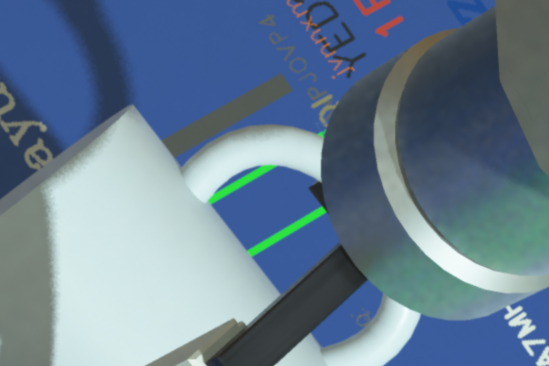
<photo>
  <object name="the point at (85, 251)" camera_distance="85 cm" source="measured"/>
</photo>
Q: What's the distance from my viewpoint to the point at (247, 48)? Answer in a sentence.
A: The distance from the camera to the point at (247, 48) is 108 cm.
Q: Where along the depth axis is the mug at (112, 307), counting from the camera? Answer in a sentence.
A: In camera coordinates, the mug at (112, 307) has a depth of 85 cm.
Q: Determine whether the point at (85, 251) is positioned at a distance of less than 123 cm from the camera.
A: Yep
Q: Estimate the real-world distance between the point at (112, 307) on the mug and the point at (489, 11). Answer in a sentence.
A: The segment joining the point at (112, 307) on the mug and the point at (489, 11) has a length of 17 cm.
